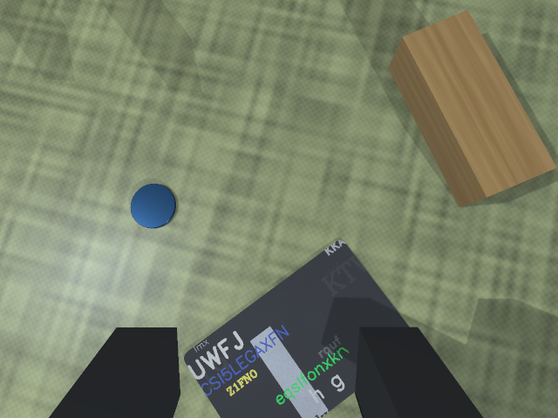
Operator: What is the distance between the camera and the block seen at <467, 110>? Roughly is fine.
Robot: 15 cm.
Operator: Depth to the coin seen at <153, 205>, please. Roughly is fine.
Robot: 17 cm.
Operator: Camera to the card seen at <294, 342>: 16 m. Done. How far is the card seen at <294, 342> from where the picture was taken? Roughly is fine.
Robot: Roughly 16 cm. The 16 m figure must have the wrong number or unit.
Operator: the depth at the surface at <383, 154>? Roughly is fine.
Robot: 17 cm.
